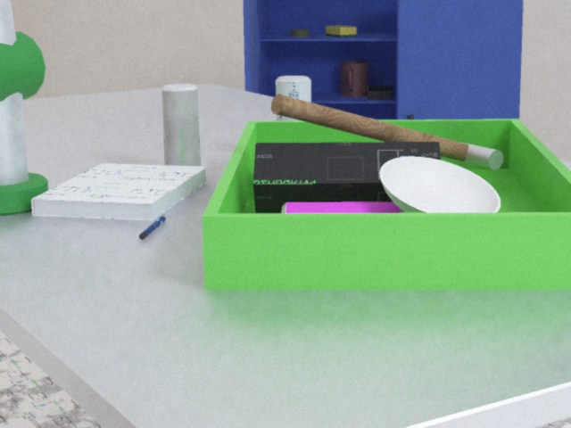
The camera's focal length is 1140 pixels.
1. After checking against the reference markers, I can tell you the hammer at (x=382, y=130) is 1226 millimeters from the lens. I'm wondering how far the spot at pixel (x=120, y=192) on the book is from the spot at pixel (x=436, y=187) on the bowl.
363 millimeters
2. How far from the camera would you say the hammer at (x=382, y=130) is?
1226 millimeters
